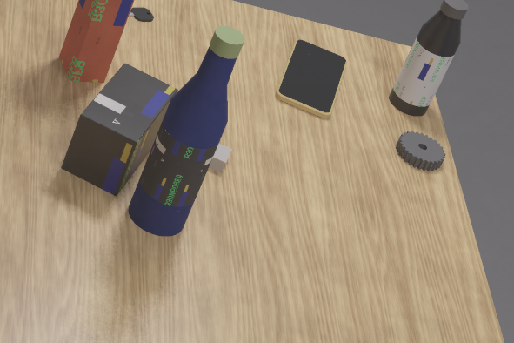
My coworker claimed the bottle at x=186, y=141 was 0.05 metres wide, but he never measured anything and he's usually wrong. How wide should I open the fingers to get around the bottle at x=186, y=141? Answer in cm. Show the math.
Distance ≈ 172.0 cm
Edges: (163, 119), (219, 141)
Apparent size = sqrt((219 - 163)^2 + (141 - 119)^2) = 60 px
Focal length ≈ 1760 px
Actual size = distance * apparent size / focal length = 172.0 * 60 / 1760 = 5.9 cm
